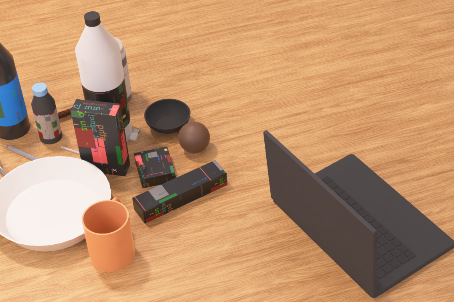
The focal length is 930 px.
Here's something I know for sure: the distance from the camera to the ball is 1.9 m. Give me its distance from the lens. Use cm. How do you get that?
Depth = 190.0 cm (given)
No estimate is needed, so the answer is 190.0 cm.
